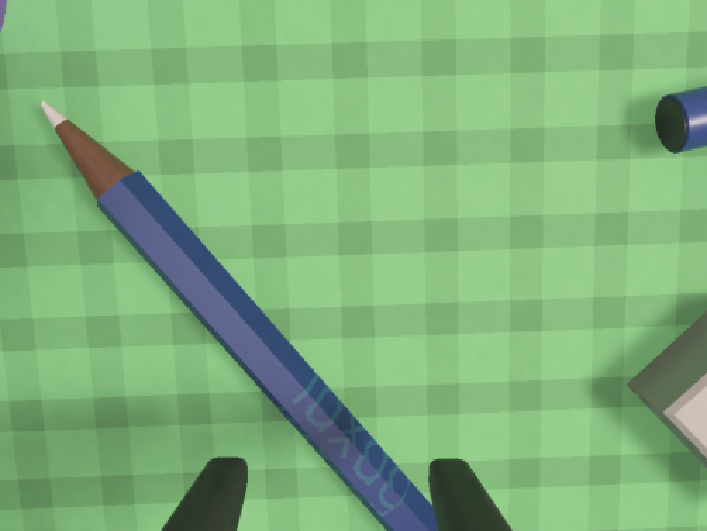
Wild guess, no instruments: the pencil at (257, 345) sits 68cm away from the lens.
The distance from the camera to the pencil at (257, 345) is 10.7cm.
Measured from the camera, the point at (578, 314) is 11.8cm away.
